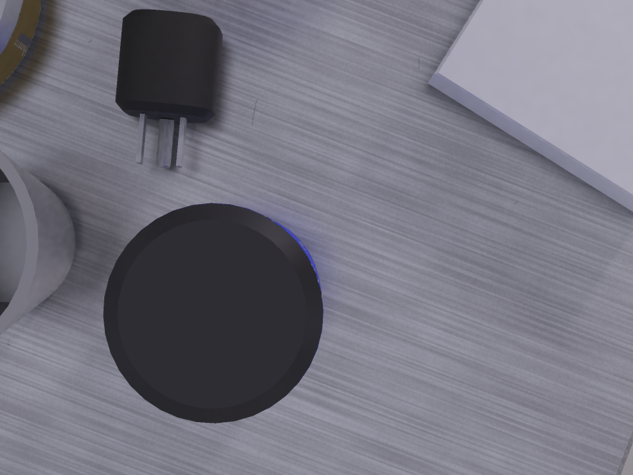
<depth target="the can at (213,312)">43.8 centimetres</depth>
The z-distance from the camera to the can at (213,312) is 43.8 centimetres.
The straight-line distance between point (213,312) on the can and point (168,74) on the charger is 15.5 centimetres.
